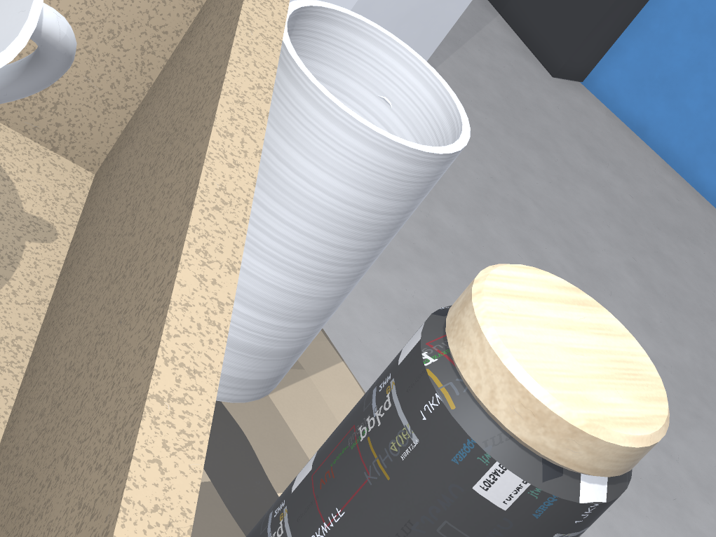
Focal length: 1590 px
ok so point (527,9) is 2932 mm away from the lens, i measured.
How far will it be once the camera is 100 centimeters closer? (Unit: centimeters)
That comes to 193.2 centimeters.
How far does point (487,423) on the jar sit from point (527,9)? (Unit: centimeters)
262.9 centimeters
